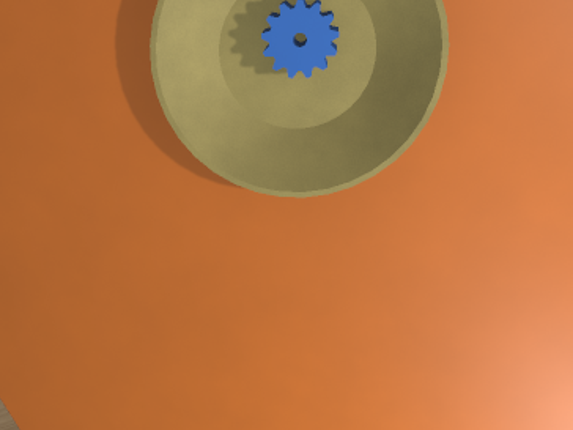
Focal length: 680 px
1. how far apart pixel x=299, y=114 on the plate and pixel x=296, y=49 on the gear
The vector from pixel x=299, y=114 on the plate to pixel x=296, y=49 on the gear has a length of 4.1 centimeters.
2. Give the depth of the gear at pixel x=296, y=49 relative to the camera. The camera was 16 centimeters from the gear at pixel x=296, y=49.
The z-distance from the camera to the gear at pixel x=296, y=49 is 16 centimeters.
